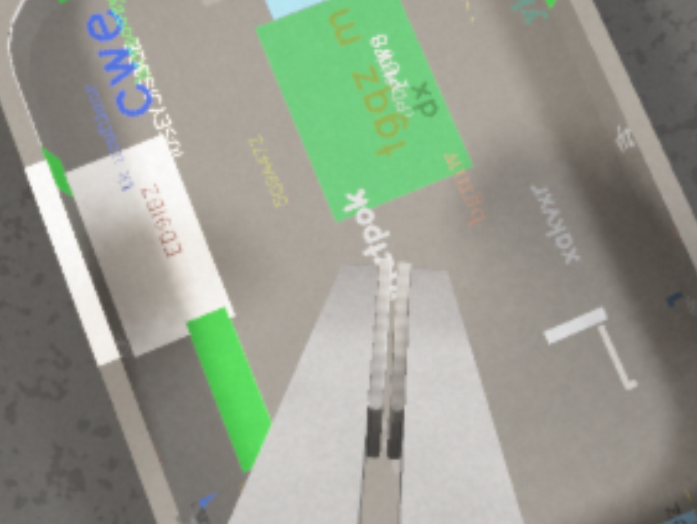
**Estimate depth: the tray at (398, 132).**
about 0.18 metres

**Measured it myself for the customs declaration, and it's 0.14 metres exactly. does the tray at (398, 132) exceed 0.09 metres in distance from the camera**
yes

